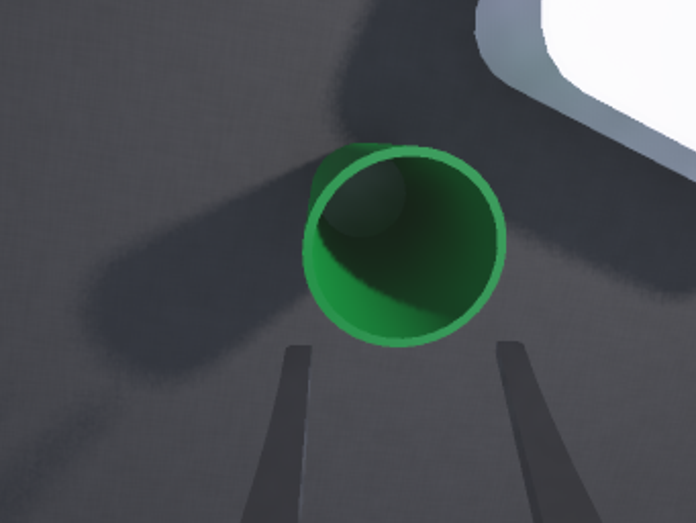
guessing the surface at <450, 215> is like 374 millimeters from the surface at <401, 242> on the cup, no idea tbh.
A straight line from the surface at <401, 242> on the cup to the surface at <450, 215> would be 39 millimeters long.
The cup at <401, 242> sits 278 millimeters from the camera.
